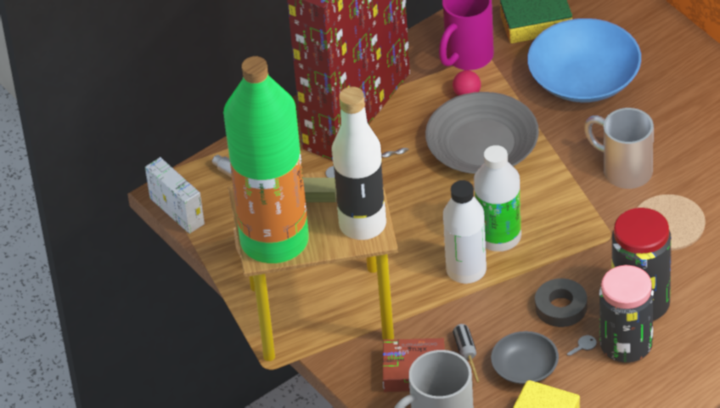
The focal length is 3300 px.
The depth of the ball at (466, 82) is 4.58 m.
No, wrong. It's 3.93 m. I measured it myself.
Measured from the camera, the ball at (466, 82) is 3.93 m away.
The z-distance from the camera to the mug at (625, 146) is 3.79 m.
